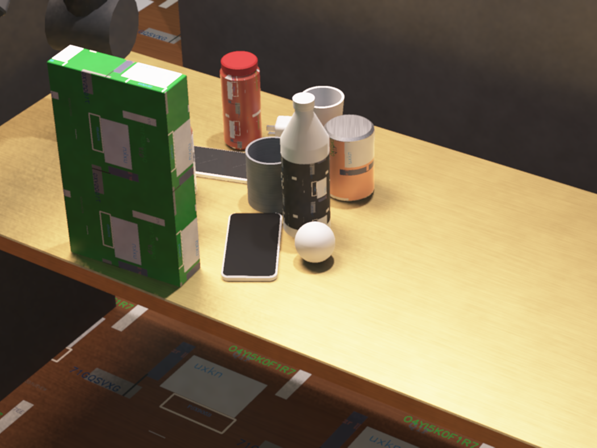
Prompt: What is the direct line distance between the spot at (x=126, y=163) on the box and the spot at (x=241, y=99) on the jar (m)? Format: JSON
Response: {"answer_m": 0.36}

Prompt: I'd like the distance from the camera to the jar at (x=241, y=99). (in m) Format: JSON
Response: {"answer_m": 2.48}

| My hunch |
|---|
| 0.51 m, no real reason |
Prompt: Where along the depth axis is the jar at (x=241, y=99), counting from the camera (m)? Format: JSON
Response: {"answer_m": 2.48}

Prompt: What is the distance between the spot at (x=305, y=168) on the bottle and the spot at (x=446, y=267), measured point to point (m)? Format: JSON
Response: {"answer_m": 0.24}

